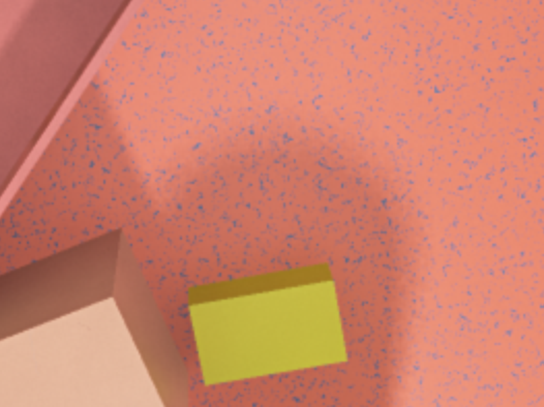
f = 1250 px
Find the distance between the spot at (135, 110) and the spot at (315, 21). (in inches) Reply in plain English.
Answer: It comes to 2.2 inches.
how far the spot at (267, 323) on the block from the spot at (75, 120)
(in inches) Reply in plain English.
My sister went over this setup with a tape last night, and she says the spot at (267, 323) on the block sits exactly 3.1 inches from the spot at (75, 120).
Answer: I get 3.1 inches.
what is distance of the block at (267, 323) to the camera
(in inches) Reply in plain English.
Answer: The depth is 14 inches.
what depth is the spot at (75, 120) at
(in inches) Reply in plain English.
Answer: Depth: 13.6 inches.
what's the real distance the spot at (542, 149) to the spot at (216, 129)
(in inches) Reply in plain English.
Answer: It comes to 3.6 inches.
